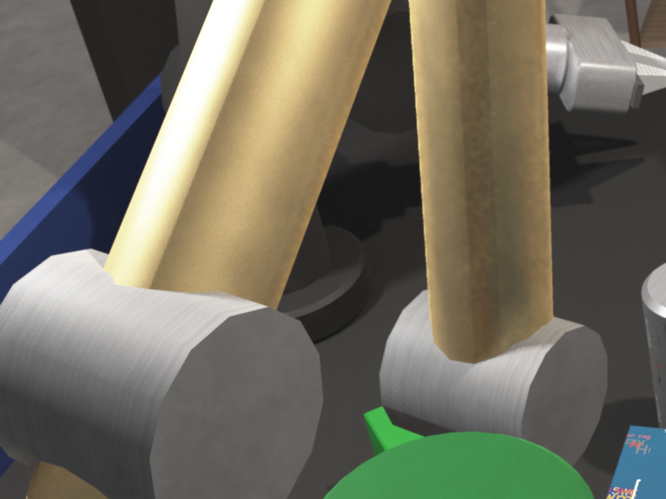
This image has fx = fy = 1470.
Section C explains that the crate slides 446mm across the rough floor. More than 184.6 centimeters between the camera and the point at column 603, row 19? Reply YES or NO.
NO
